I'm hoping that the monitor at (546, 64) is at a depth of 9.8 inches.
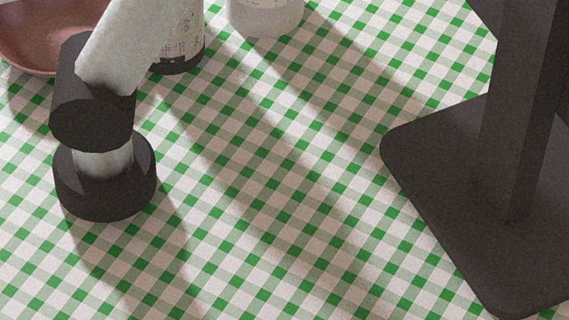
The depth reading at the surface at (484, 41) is 54.9 inches.
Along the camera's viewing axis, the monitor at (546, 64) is 43 inches out.
